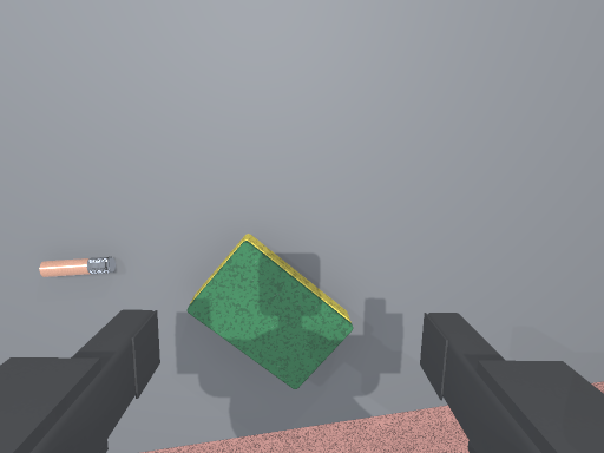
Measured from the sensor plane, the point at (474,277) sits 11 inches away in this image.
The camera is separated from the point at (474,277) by 11 inches.
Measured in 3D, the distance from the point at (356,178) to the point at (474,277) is 4 inches.
